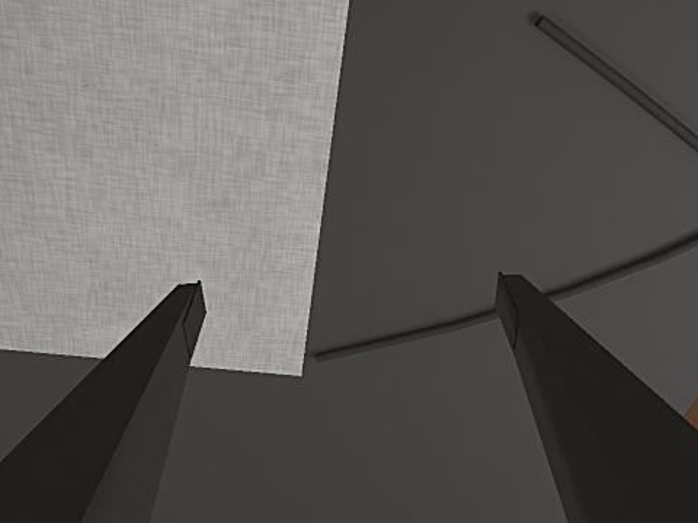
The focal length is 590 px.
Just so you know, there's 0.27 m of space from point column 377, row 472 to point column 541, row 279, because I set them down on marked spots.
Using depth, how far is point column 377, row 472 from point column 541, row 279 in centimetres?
27 centimetres
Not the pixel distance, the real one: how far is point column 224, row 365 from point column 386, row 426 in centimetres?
16.9 centimetres
